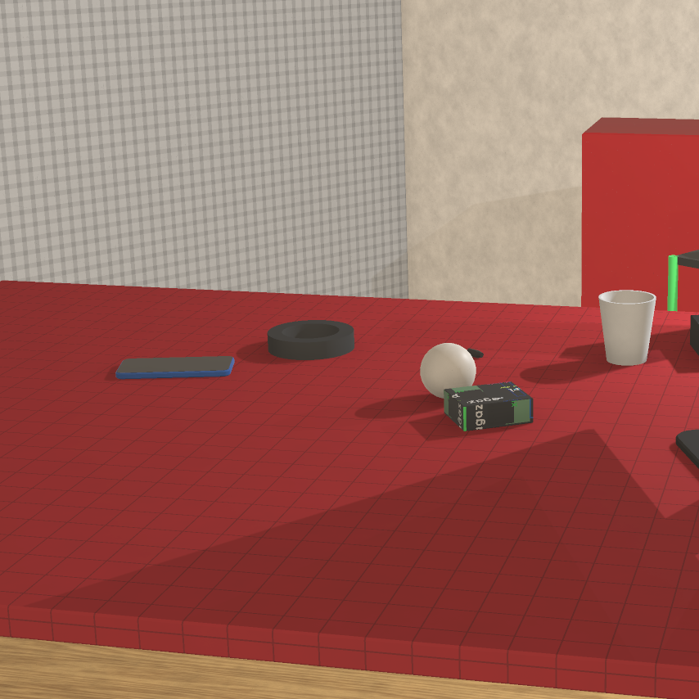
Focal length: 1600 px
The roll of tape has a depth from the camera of 2.09 m.
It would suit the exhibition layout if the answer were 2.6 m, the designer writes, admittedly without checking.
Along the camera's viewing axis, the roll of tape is 2.09 m out.
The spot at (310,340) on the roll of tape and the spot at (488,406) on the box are 0.38 m apart.
